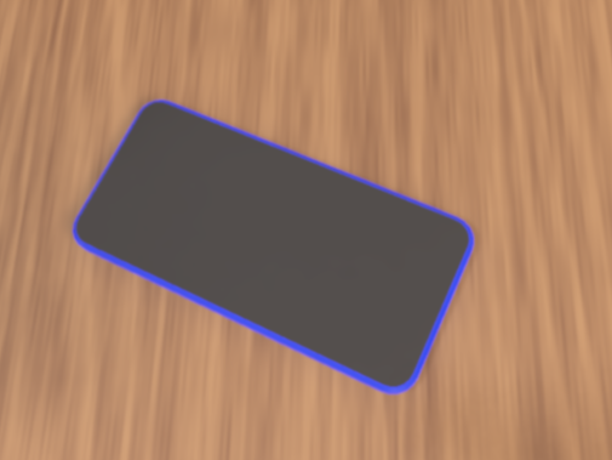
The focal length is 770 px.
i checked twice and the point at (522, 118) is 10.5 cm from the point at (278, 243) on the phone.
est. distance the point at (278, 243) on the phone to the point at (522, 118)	10.5 cm
